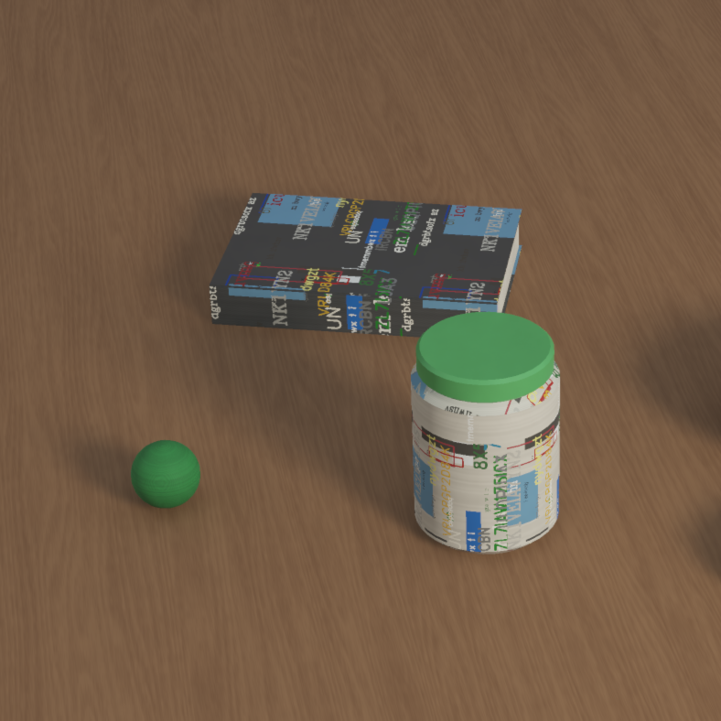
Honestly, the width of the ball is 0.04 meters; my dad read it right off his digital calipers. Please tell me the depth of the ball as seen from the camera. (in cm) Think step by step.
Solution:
Real size = 4.0 cm (from the question)
Edges: (131, 474), (199, 474)
Size in pixels = 199 − 131 = 68 px
Focal length ≈ 2430 px
Depth = focal length × real size / size in pixels = 2430 × 4.0 / 68 = 142.9 cm
